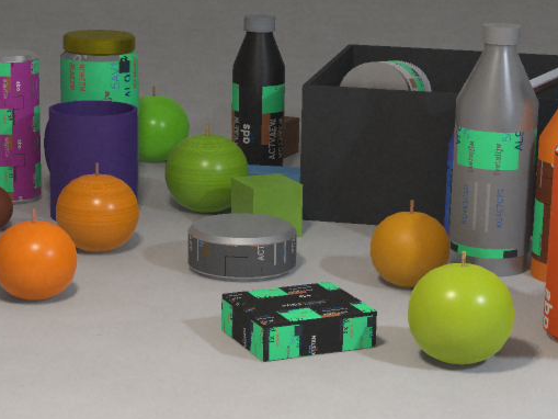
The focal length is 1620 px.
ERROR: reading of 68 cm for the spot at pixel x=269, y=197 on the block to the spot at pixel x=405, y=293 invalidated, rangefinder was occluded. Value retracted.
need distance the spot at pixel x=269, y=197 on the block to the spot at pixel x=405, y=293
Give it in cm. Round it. Around 18 cm.
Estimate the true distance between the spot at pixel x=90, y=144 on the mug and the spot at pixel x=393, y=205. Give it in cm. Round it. About 27 cm.
